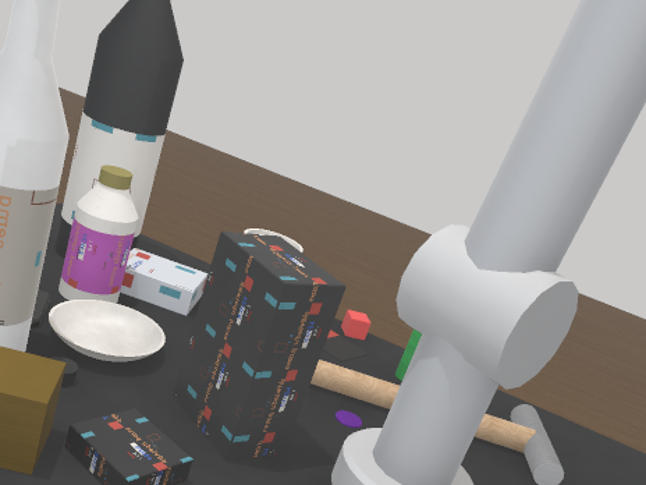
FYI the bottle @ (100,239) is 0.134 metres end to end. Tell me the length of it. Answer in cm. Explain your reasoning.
Physical size: about 13.4 cm (as stated)
Answer: 13.4 cm
